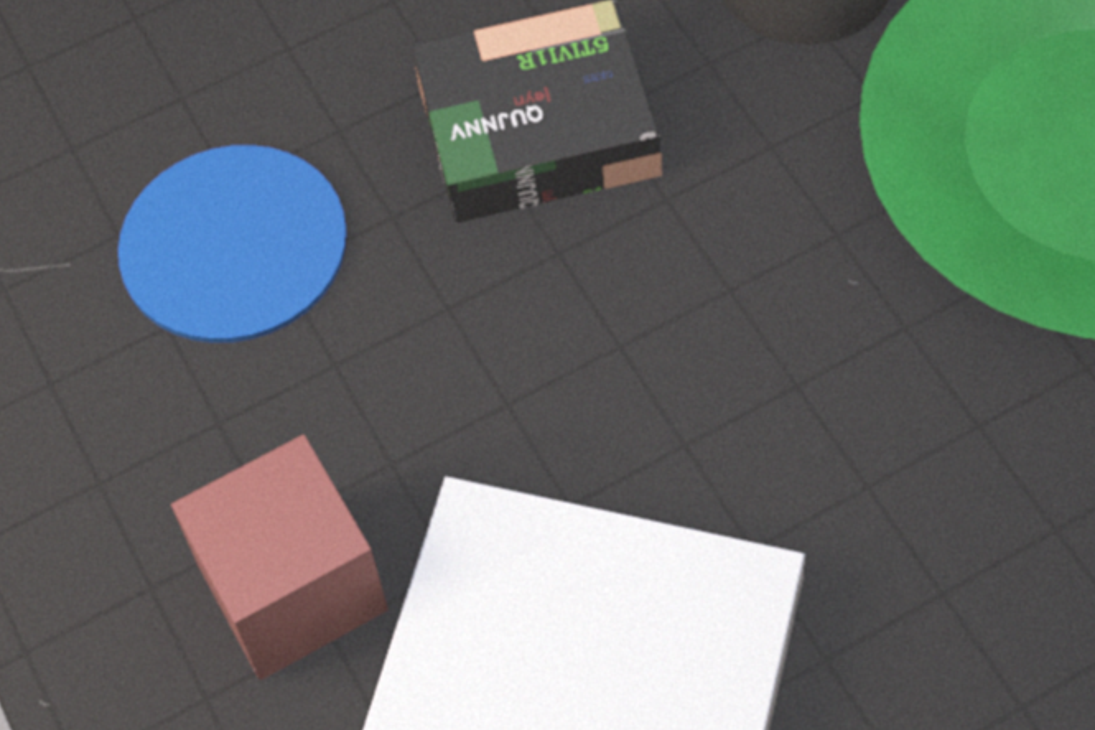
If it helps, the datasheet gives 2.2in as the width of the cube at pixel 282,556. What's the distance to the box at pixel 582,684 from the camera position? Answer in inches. 34
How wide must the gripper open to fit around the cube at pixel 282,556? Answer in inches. 2.2
